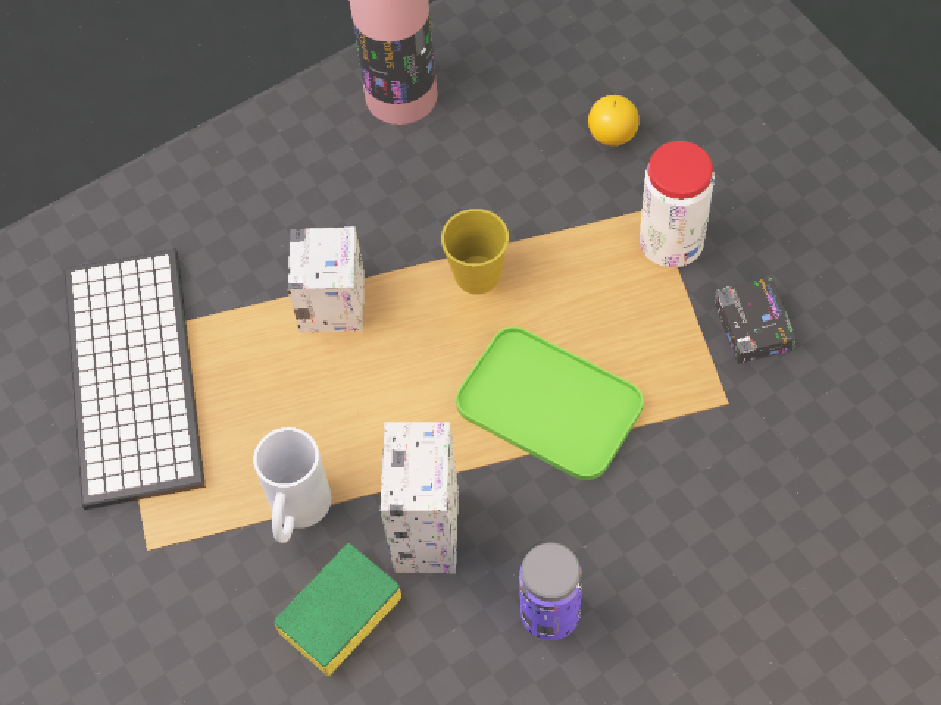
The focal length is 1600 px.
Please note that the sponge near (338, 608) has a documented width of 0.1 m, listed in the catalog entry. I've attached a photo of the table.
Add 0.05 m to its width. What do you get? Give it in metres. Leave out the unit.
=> 0.15
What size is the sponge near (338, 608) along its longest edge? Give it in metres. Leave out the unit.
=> 0.15
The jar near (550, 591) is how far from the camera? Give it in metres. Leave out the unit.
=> 1.94
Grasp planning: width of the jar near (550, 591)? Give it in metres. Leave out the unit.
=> 0.07
